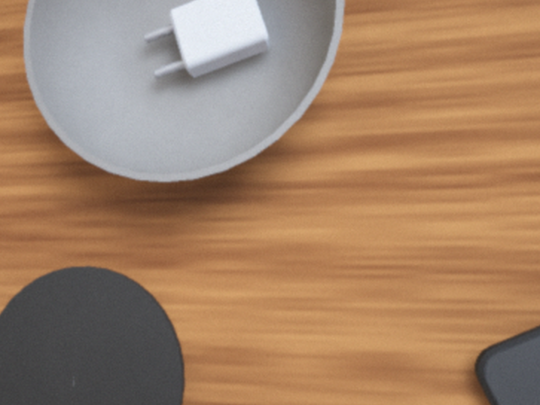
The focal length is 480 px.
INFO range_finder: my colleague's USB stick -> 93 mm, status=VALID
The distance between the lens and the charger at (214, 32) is 212 mm.
